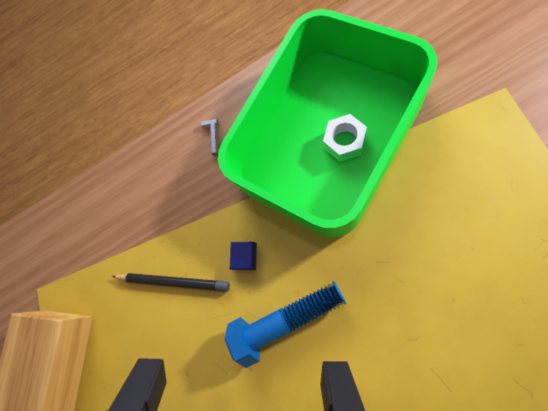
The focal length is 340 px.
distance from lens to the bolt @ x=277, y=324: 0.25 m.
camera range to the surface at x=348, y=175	0.287 m.
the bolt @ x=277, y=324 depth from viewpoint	0.25 m.
